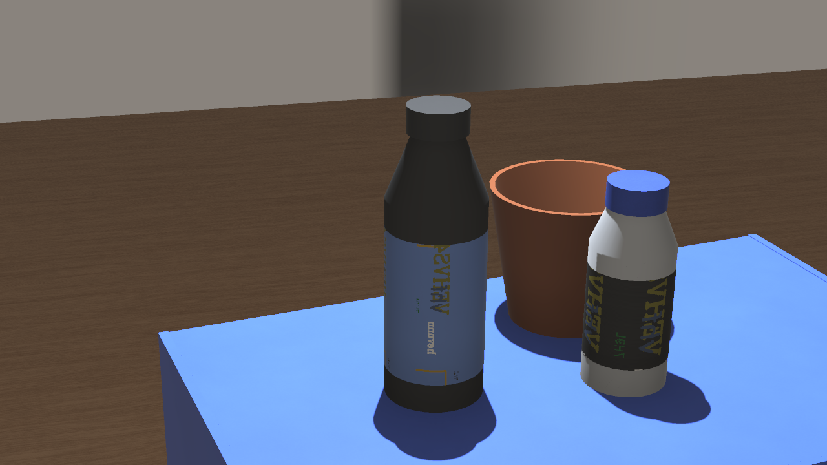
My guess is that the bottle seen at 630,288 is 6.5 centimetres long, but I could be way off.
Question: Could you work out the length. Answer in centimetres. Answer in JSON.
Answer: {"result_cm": 11.3}

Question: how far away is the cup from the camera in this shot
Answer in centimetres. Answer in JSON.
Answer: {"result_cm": 69.1}

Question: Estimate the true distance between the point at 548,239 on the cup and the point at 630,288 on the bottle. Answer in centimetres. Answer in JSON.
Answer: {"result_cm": 6.6}

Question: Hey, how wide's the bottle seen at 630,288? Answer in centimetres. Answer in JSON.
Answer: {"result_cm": 4.2}

